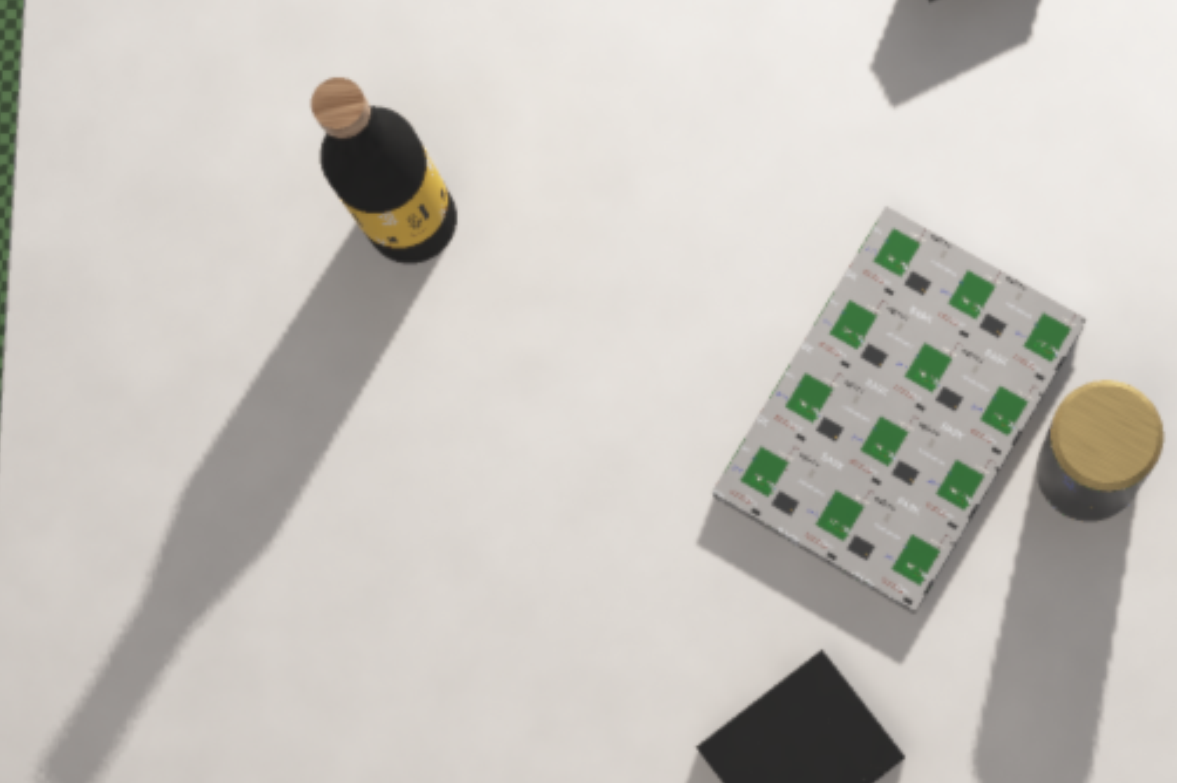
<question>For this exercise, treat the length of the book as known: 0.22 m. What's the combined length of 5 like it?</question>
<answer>That would be 1.1 m.</answer>
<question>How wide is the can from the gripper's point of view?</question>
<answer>0.06 m</answer>
